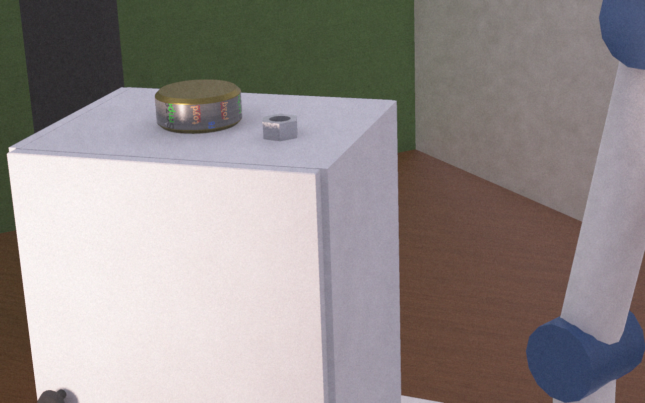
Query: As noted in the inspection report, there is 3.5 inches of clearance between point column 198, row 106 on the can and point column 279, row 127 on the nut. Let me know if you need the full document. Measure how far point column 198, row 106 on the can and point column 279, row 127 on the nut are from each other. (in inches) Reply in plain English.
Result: 3.5 inches
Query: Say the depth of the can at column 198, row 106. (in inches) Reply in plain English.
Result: It's 48.6 inches away.
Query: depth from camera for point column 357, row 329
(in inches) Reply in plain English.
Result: The depth is 49.5 inches.
